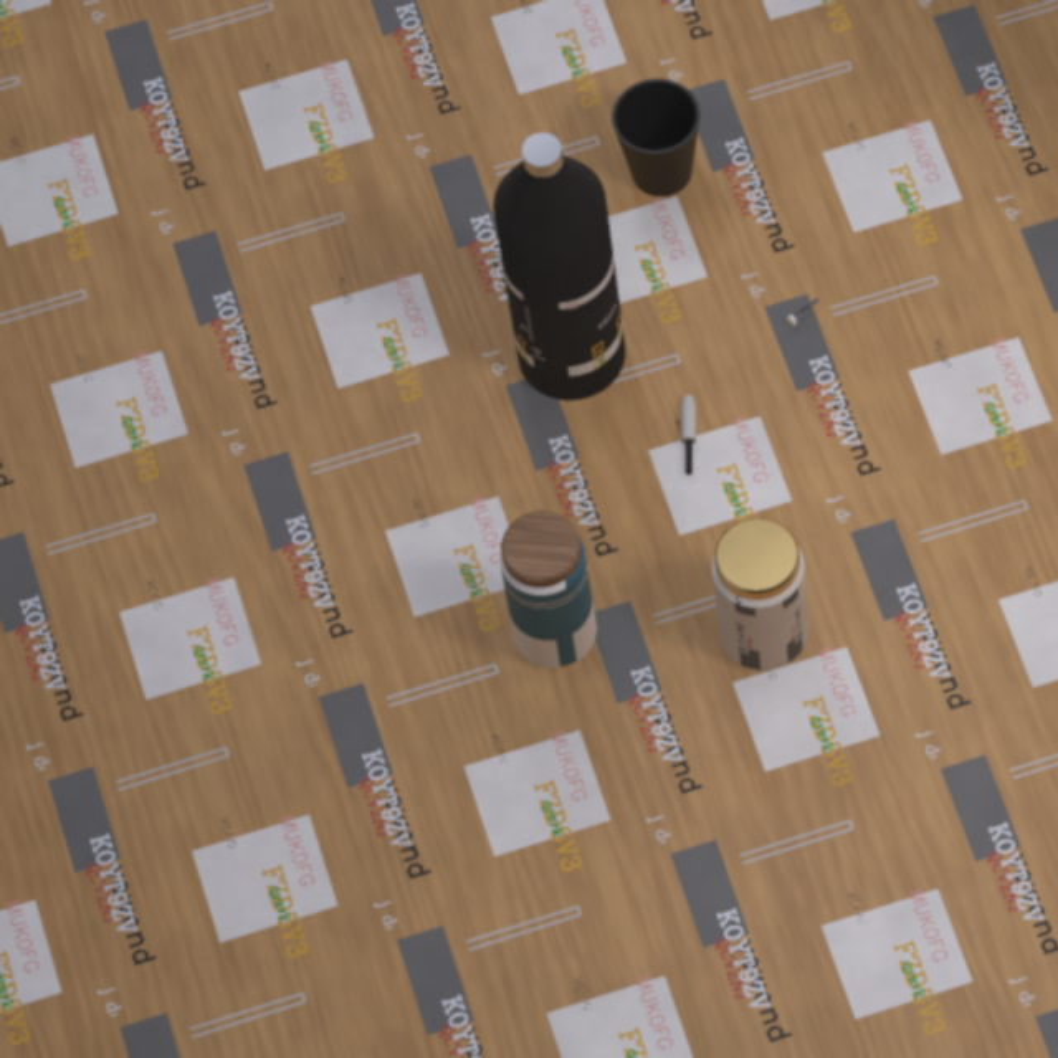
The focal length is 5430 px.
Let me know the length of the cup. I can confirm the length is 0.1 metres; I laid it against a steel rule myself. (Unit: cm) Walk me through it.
Physical size = 10.0 cm (from the question)
So the length is 10.0 cm.
